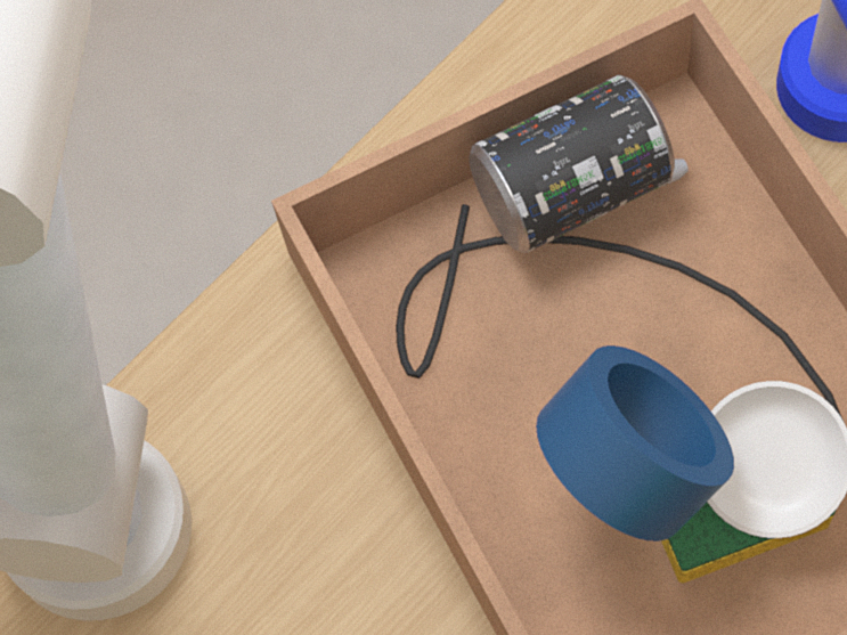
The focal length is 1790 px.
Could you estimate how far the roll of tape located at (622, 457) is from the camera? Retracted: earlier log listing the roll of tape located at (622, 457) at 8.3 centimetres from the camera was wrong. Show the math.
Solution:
Actual size ~ 9.9 cm
Endpoints: (569, 379), (698, 508)
Size in the image = sqrt((698 - 569)**2 + (508 - 379)**2) = 182 px
Depth = focal length * actual size / size in the image = 1790 * 9.9 / 182 = 97.4 cm
